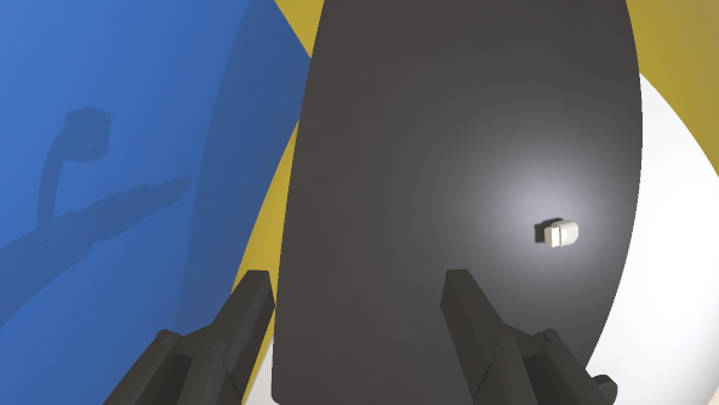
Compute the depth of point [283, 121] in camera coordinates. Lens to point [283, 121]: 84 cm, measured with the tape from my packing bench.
84 cm.

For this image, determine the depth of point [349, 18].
Around 21.2 cm.

